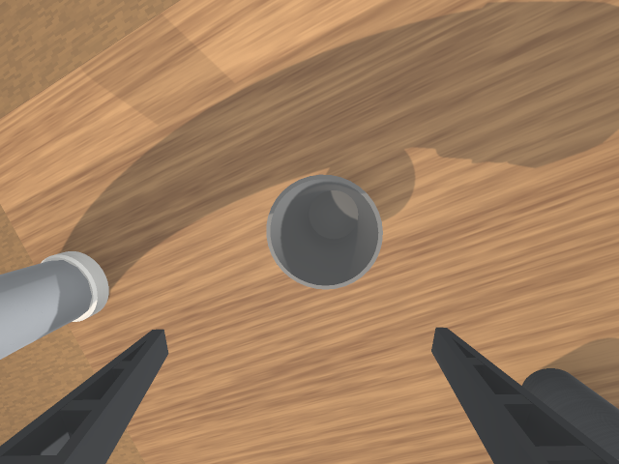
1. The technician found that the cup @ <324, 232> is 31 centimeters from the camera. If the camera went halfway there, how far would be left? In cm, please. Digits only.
15.5
